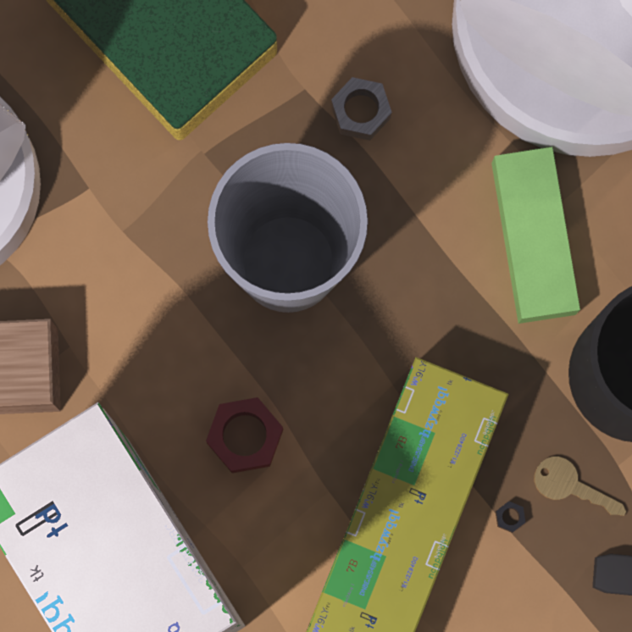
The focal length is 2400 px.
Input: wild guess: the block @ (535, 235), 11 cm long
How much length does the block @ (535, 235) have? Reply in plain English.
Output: About 8.1 cm.
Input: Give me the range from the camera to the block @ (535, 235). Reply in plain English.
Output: Roughly 113.9 cm.
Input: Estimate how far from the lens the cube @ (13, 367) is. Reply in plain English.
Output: The camera is 111.7 cm from the cube @ (13, 367).
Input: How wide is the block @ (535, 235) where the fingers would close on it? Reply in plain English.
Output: I'd estimate 2.9 cm.
